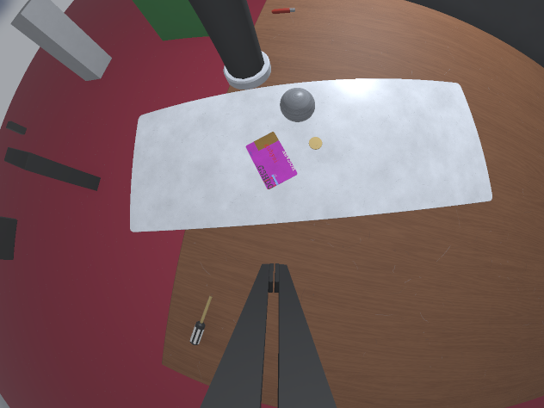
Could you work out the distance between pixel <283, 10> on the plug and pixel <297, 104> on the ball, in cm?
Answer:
30.8 cm
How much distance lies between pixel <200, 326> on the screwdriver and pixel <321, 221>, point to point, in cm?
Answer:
25.9 cm
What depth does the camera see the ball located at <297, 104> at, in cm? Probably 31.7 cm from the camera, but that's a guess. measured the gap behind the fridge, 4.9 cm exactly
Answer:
34.2 cm
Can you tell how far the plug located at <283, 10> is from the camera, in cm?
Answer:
43.6 cm
